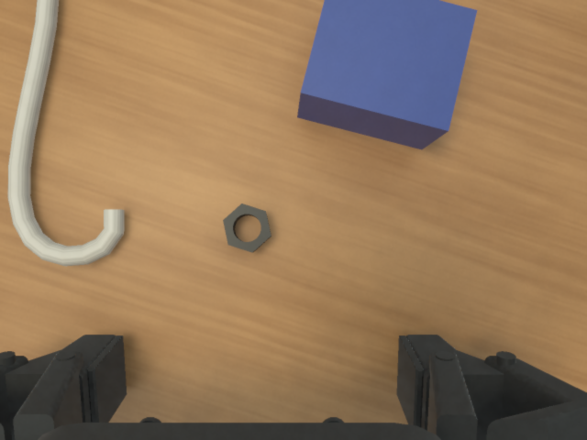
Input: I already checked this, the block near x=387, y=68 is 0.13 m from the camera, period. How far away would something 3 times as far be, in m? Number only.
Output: 0.39
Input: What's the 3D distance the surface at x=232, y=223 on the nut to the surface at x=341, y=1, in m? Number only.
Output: 0.067
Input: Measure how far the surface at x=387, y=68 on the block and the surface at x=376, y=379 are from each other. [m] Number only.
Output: 0.089
